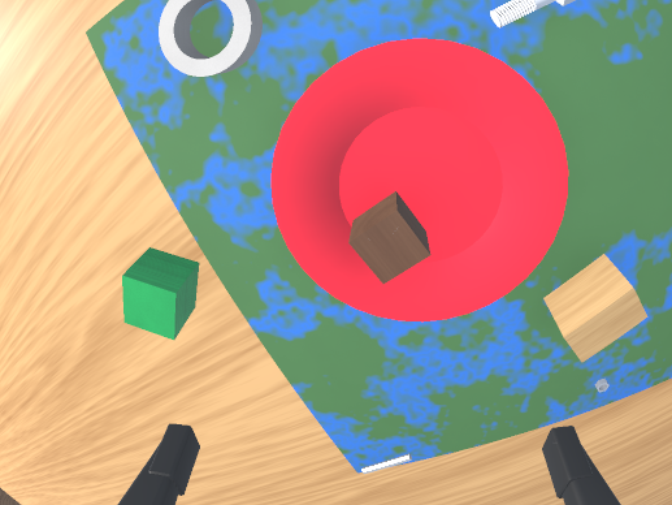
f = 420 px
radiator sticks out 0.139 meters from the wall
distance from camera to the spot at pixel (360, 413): 0.307 meters.
